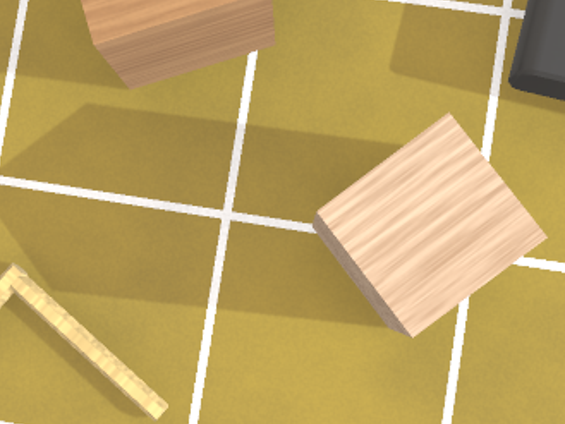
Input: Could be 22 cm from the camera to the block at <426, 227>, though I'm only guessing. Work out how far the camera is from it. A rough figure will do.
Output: 15 cm.
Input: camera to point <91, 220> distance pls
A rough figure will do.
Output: 19 cm.
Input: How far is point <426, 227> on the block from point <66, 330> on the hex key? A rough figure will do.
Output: 9 cm.
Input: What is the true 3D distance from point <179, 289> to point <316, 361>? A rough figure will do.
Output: 4 cm.
